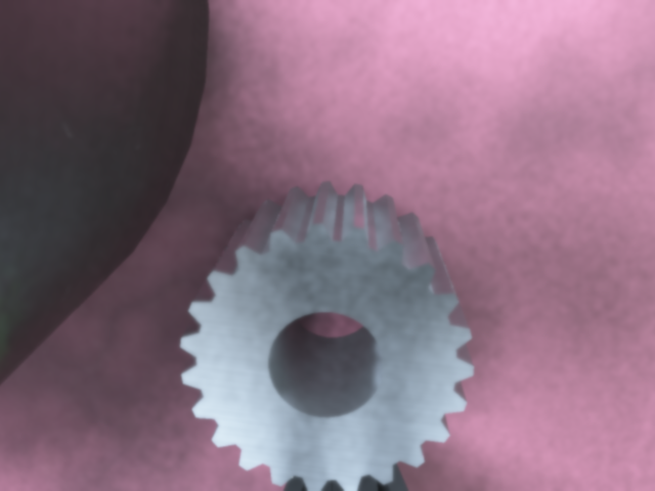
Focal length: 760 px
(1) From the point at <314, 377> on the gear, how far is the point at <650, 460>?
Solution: It's about 1.9 in.
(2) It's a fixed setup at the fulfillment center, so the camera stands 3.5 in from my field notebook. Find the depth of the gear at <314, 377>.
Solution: About 3.4 in.
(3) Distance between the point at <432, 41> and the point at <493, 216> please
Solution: It's about 0.9 in.
